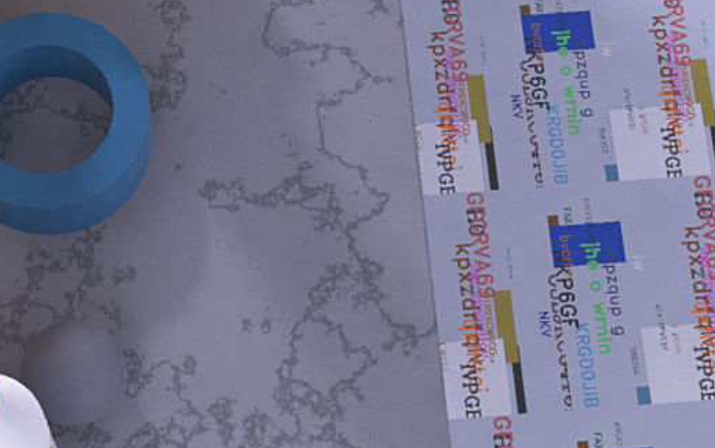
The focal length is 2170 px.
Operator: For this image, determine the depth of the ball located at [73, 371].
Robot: 1131 mm.
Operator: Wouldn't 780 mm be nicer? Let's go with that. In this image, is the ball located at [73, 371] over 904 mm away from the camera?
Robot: Yes.
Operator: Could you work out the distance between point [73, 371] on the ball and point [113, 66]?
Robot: 176 mm.
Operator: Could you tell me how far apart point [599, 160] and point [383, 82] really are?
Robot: 855 mm.
